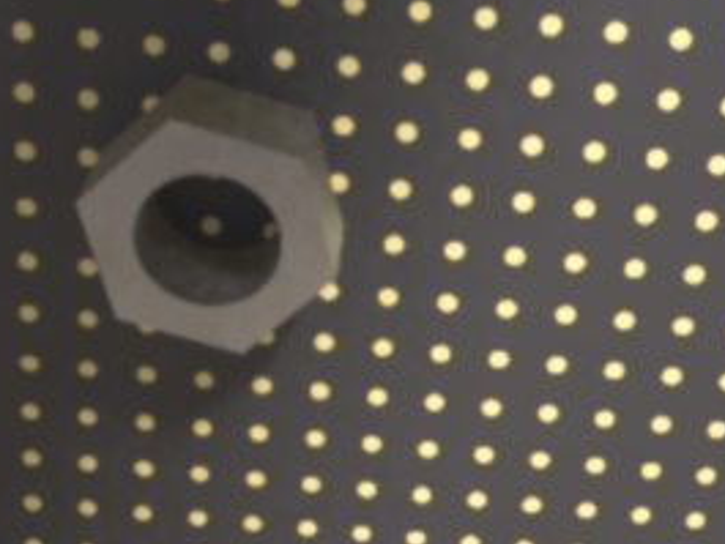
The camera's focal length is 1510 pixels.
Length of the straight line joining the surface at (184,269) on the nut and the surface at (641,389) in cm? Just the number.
7.4

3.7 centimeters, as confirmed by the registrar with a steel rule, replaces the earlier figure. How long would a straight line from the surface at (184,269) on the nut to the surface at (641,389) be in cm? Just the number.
3.7

